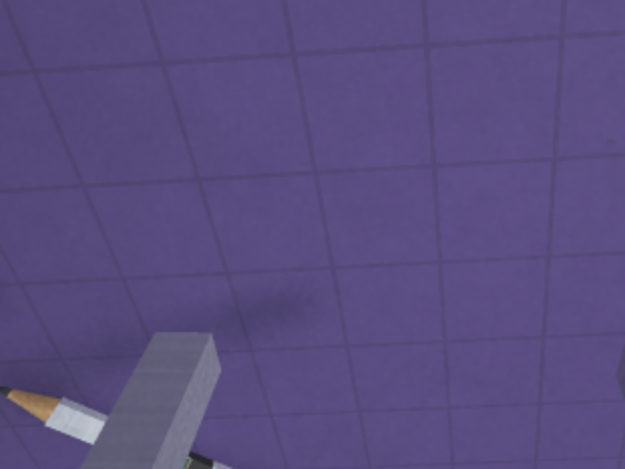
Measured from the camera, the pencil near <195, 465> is 19 cm away.
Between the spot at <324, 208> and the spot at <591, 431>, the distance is 11 cm.
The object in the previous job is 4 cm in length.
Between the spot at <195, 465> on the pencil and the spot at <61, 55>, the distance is 13 cm.
